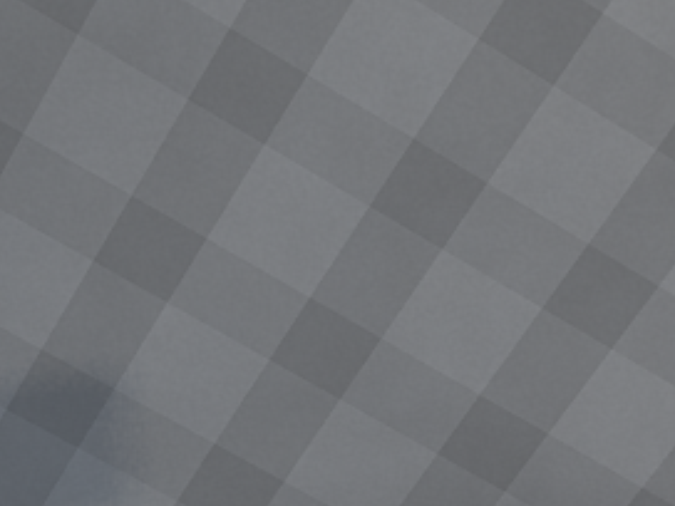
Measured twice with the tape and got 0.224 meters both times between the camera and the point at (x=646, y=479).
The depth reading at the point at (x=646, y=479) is 0.224 meters.
